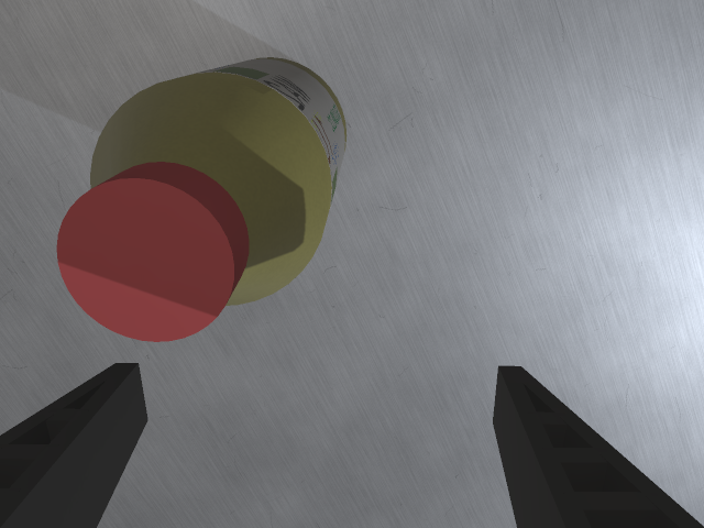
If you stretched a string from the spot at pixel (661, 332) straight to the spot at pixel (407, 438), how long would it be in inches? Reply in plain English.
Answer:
Approximately 4.9 inches.
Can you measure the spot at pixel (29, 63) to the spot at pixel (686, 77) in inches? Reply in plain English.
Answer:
I get 9.6 inches.
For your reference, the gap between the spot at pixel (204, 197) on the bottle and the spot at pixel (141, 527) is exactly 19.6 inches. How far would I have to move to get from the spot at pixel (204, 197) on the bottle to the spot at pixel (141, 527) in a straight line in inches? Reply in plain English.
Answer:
The stated value is 19.6 inches.
